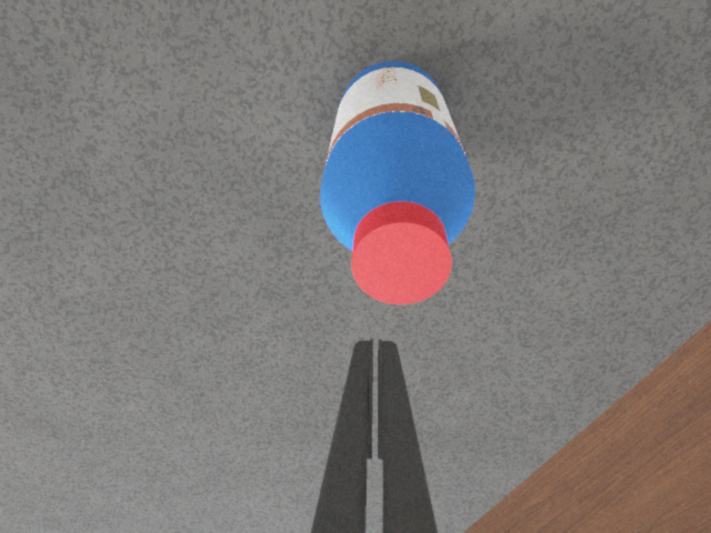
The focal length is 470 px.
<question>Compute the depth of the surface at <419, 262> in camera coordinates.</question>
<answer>5.6 inches</answer>
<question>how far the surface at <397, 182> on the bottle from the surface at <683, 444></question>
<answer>81.2 inches</answer>
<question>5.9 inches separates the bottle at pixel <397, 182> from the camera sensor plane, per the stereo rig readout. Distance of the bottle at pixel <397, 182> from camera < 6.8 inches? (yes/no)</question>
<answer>Yes</answer>
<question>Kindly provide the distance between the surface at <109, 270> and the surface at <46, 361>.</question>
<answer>4.8 inches</answer>
